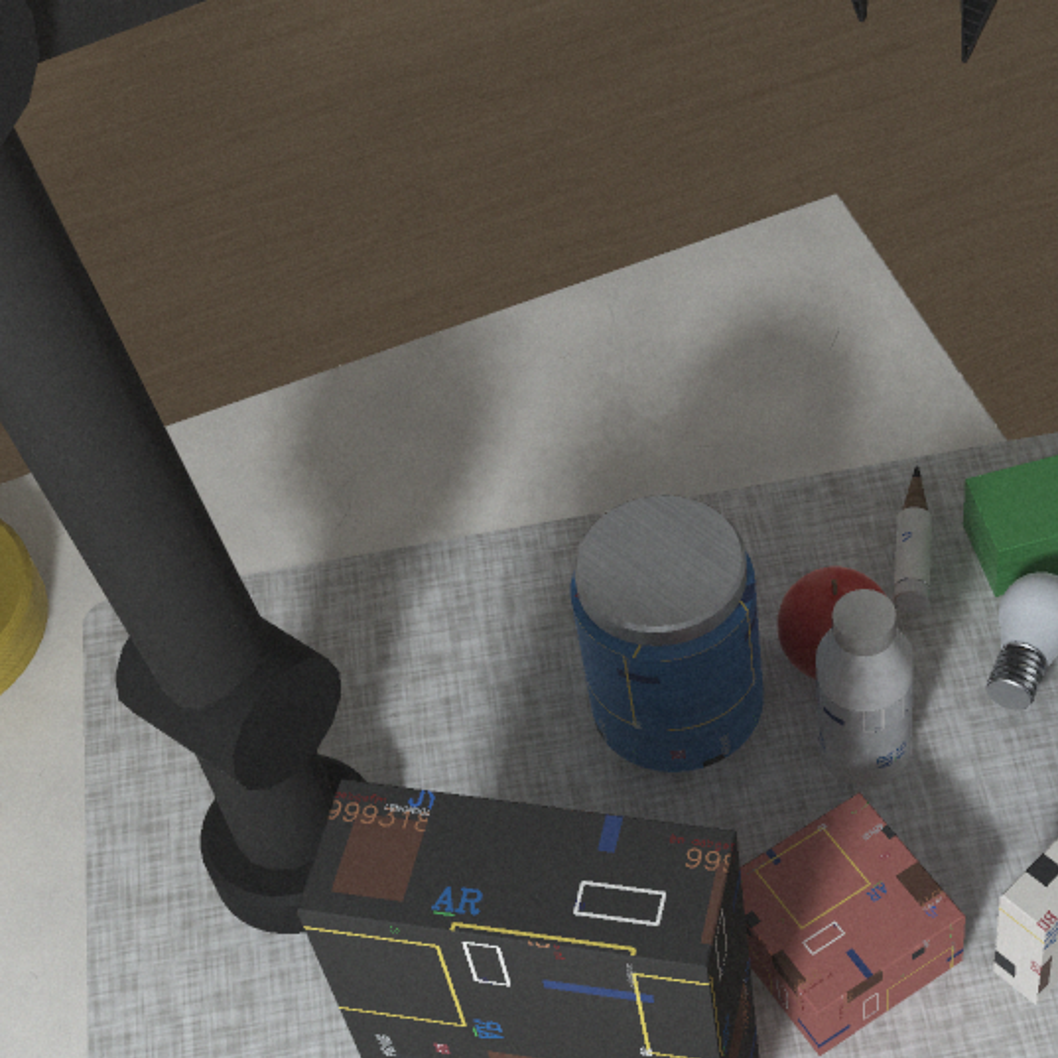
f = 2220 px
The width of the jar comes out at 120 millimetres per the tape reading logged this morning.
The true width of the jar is 120 millimetres.
